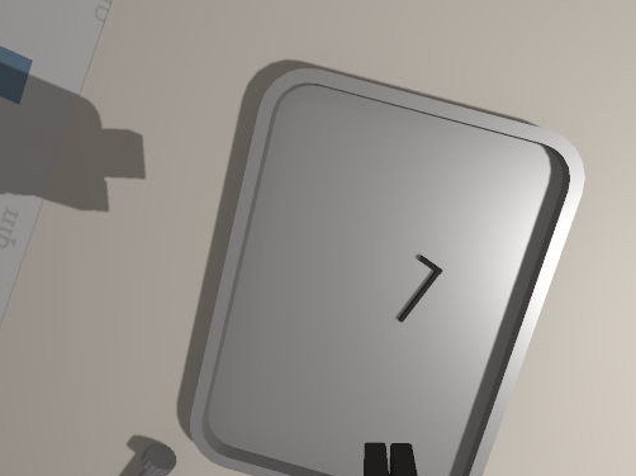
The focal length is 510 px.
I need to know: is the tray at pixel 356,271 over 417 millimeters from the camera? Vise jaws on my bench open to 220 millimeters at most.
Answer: No.
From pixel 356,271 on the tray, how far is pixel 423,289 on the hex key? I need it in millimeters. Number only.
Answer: 36
